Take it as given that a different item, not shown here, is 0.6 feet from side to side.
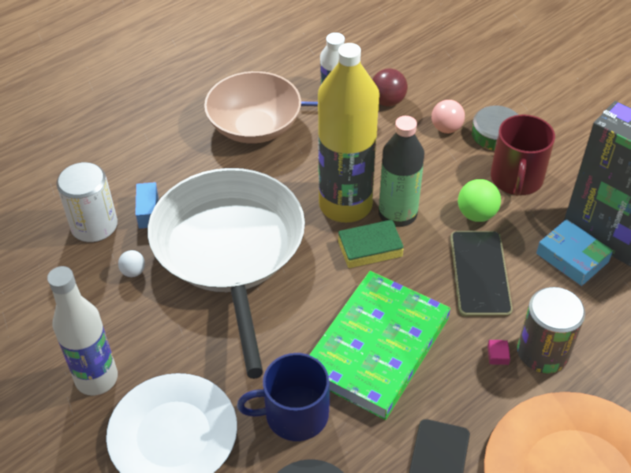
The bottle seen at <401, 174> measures 0.2 feet across.
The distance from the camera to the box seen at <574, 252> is 4.6 feet.
